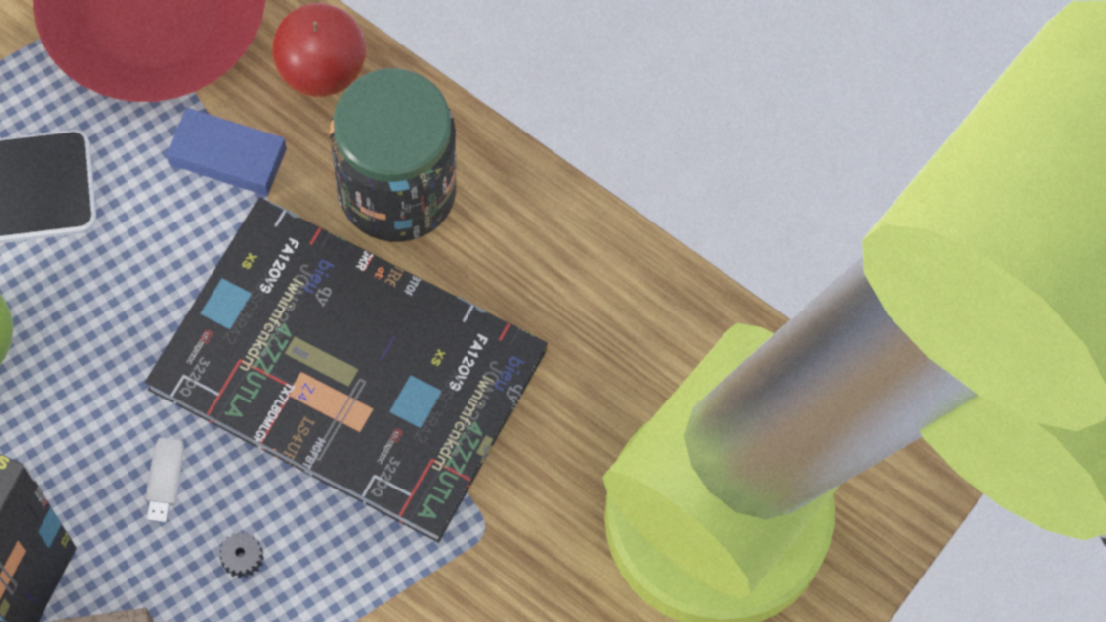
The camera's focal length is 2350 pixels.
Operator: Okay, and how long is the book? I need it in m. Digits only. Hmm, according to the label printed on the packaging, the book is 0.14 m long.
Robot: 0.14
